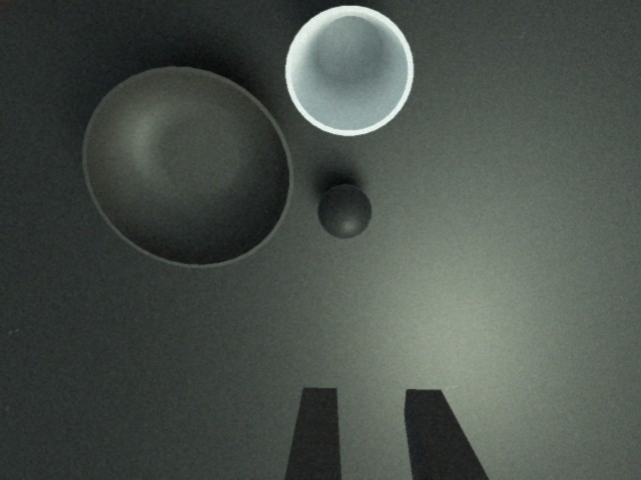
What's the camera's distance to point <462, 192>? approximately 49.1cm
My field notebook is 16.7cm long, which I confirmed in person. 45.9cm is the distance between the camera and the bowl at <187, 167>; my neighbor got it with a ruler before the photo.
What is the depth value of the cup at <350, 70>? approximately 42.2cm
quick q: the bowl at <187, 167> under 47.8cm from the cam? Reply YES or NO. YES
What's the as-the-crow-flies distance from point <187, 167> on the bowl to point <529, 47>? approximately 25.7cm
